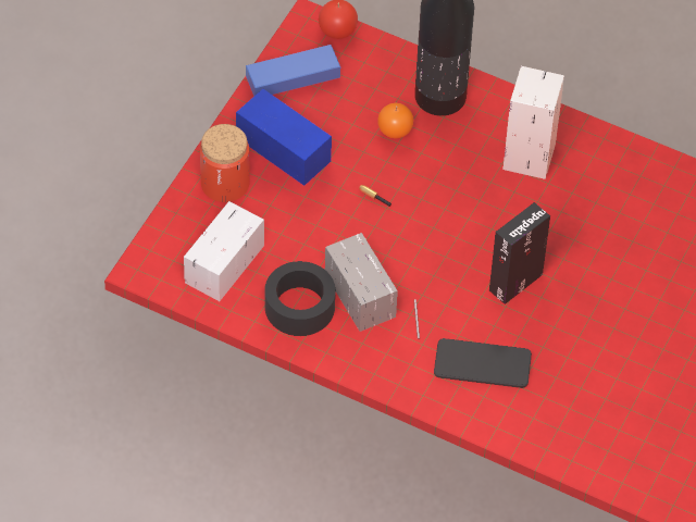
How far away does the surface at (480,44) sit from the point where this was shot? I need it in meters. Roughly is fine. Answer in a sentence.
The distance between the lens and the surface at (480,44) is 6.2 m.
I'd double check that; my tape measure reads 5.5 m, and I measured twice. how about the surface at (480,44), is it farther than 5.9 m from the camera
No.
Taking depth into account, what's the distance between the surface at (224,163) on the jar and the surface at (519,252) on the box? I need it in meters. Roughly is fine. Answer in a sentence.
Measured in 3D, the distance from the surface at (224,163) on the jar to the surface at (519,252) on the box is 0.4 m.
